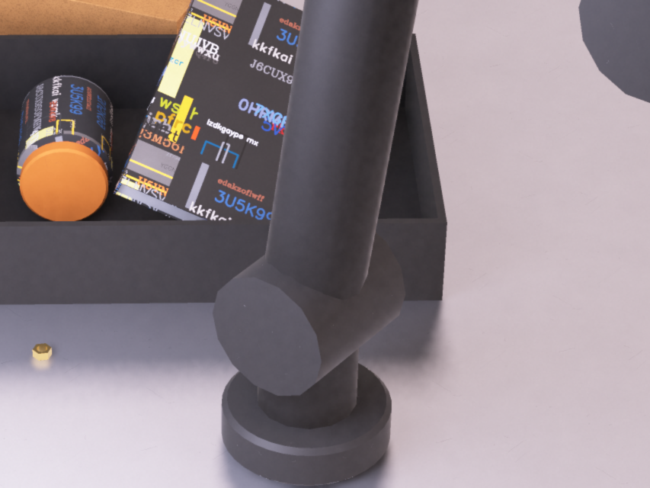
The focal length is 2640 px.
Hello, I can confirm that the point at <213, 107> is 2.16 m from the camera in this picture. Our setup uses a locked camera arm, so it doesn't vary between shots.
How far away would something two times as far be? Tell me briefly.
It works out to 4.32 m.
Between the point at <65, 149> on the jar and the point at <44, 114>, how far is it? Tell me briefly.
I get 0.06 m.
